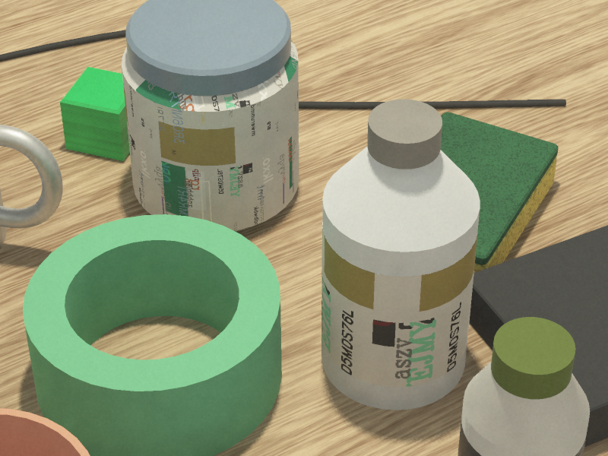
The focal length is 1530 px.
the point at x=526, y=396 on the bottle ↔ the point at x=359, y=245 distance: 103 millimeters.
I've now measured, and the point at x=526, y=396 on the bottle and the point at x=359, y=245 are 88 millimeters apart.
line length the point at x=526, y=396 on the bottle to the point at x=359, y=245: 88 millimeters.
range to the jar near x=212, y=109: 609 millimeters.
